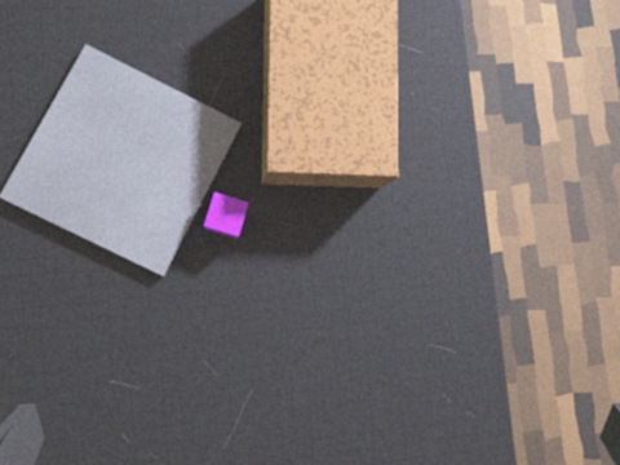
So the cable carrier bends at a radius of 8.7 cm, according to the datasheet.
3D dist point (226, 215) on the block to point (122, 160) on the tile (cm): 7.3
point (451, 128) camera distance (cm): 37.6
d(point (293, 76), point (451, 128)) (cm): 11.8
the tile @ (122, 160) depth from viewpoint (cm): 33.4
